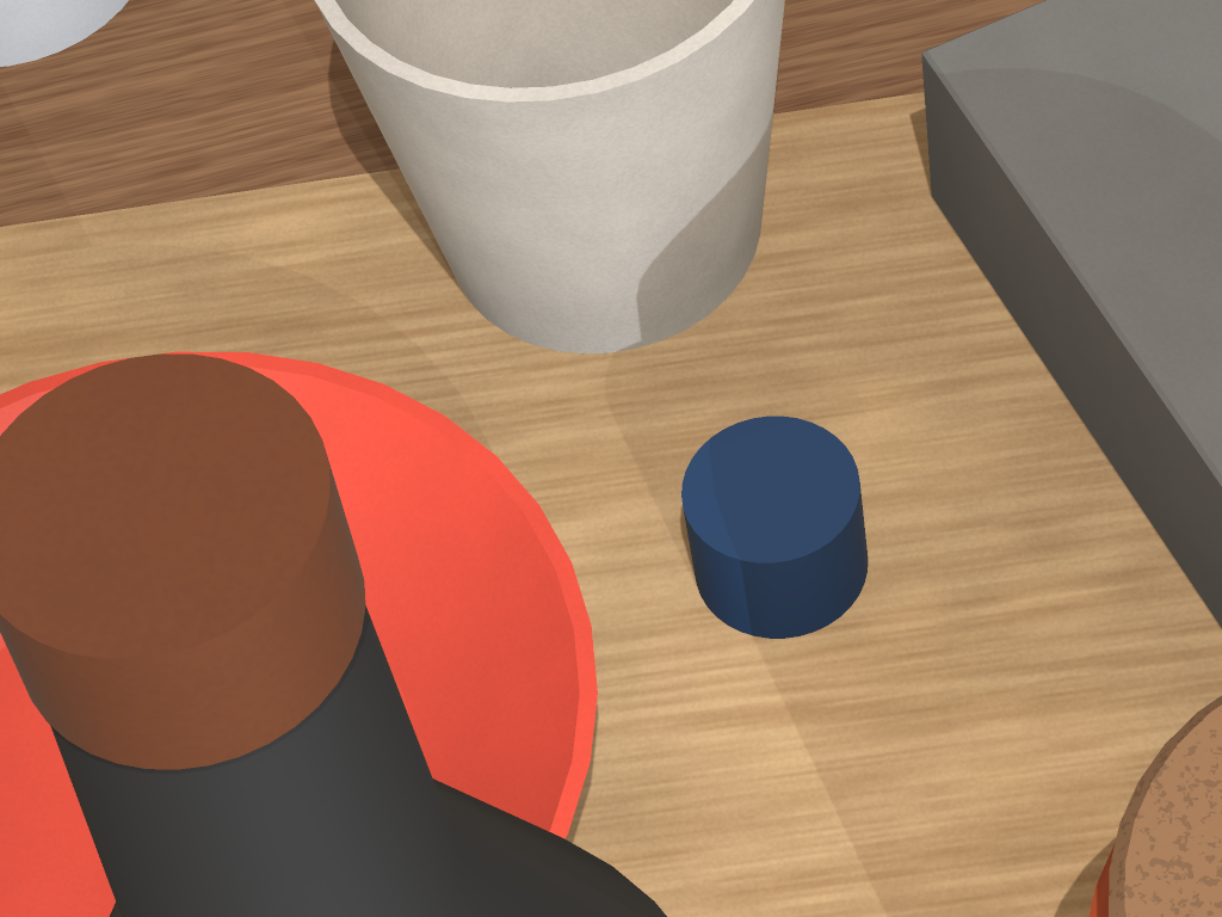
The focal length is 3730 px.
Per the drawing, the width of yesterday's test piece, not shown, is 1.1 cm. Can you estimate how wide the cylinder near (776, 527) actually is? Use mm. 30
